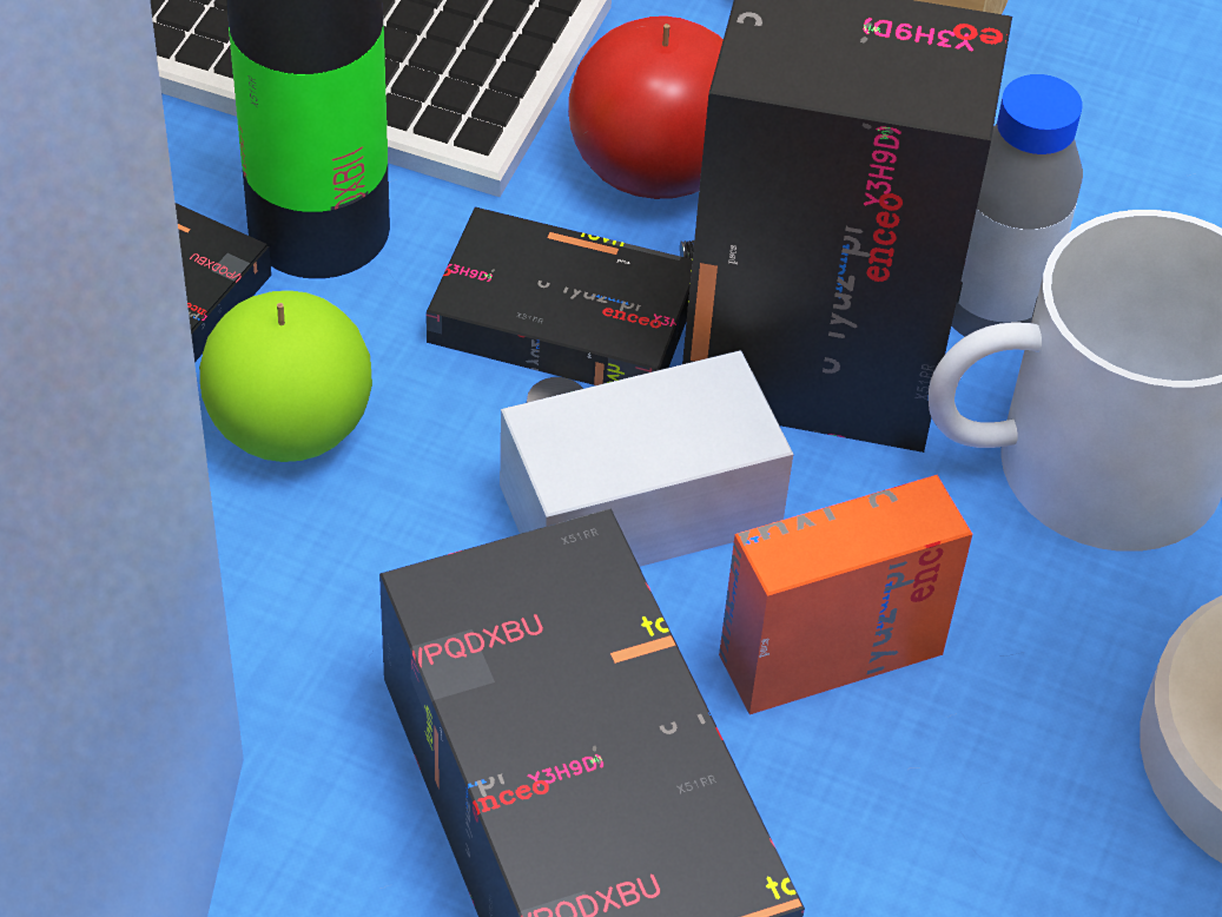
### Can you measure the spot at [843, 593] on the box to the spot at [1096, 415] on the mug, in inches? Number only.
4.8

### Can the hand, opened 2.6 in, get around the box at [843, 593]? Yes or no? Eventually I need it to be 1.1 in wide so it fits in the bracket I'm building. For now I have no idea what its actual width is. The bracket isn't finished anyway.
no

